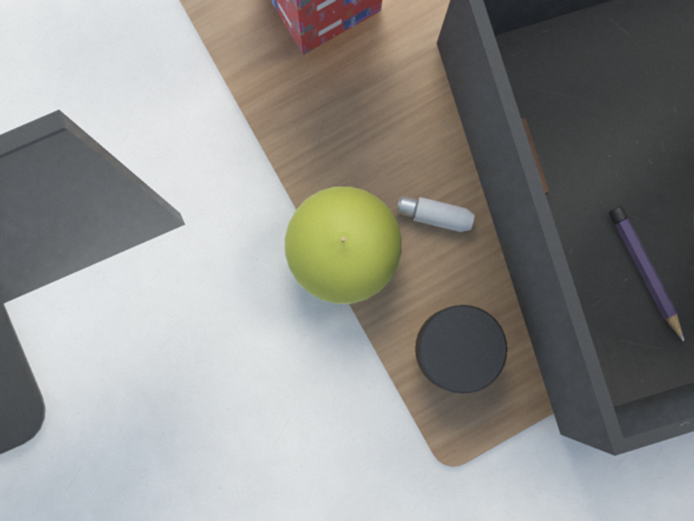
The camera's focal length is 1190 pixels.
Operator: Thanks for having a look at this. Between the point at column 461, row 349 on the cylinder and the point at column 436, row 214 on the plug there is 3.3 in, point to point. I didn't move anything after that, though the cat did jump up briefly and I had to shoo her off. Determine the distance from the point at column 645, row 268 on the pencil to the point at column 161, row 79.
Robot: Approx. 12.3 in
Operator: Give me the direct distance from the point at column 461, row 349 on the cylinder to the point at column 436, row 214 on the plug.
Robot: 3.3 in
